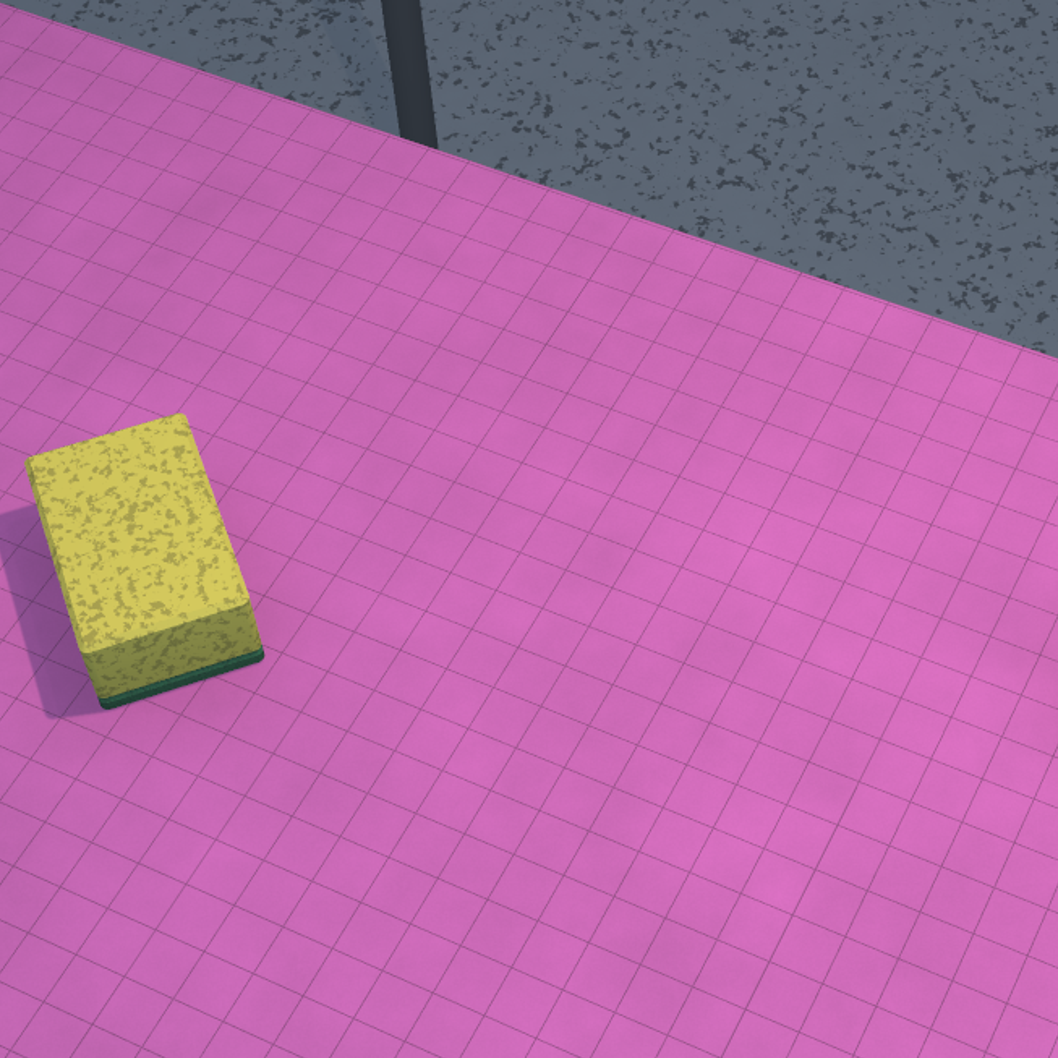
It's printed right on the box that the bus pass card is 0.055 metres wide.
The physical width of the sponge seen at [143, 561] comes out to 0.06 metres.
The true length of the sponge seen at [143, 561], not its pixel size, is 0.09 metres.
